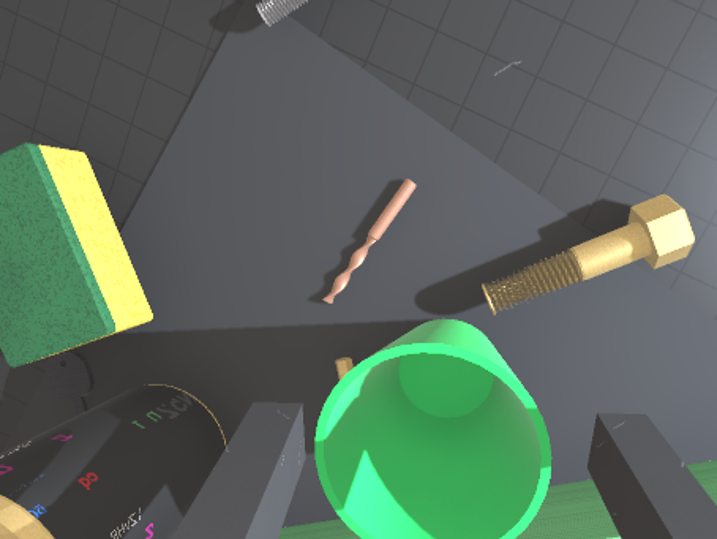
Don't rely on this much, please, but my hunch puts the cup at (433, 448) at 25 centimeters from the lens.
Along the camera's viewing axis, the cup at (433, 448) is 21.1 centimeters out.
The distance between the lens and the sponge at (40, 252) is 24.2 centimeters.
